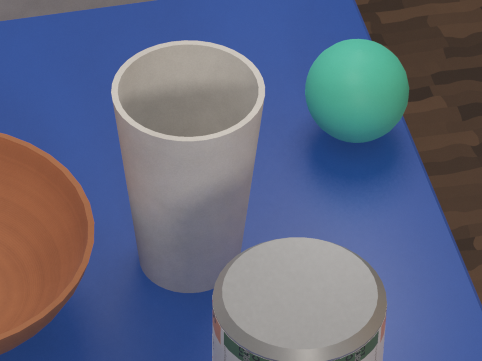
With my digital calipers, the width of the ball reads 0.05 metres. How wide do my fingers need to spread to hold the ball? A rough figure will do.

0.05 metres

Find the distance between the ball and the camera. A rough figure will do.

1.1 metres

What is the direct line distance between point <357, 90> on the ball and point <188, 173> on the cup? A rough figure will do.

0.14 metres

